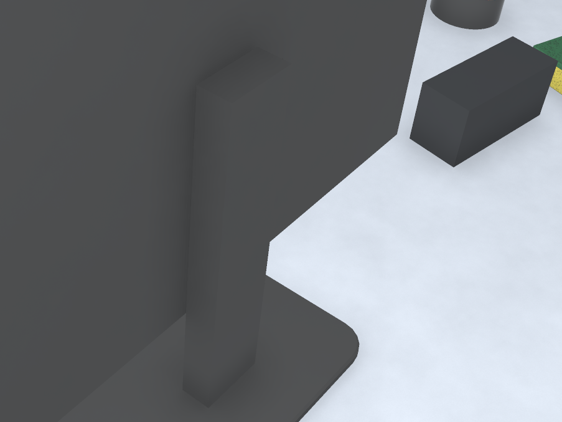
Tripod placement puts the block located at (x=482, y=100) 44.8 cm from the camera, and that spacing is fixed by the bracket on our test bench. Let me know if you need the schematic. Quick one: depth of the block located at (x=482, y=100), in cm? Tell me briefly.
44.8 cm, as you mentioned.

